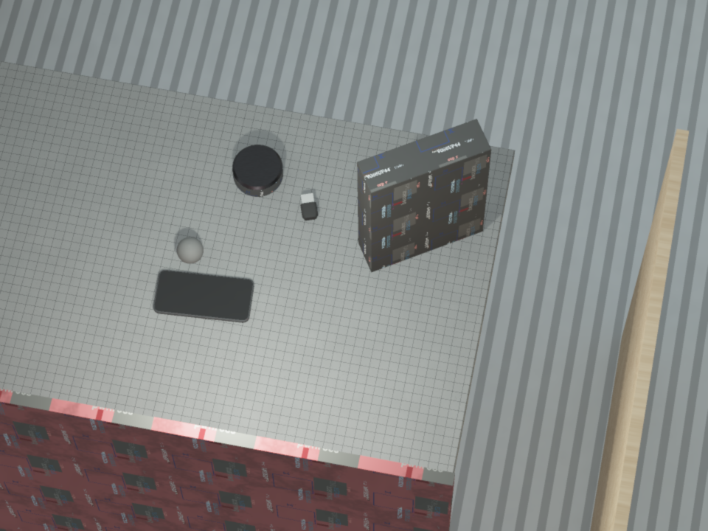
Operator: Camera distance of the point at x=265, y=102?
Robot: around 4.79 metres
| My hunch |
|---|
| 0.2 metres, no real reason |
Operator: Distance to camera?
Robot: around 4.79 metres
